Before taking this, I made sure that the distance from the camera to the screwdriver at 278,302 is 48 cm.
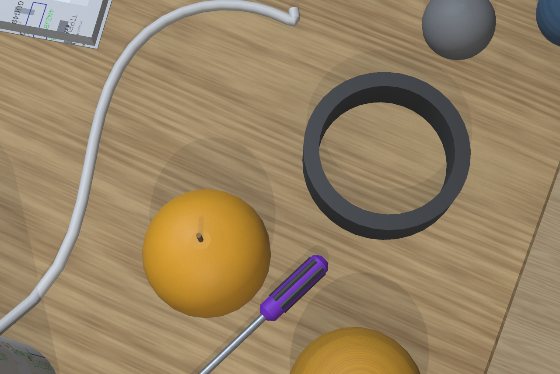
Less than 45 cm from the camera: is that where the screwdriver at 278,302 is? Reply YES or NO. NO.
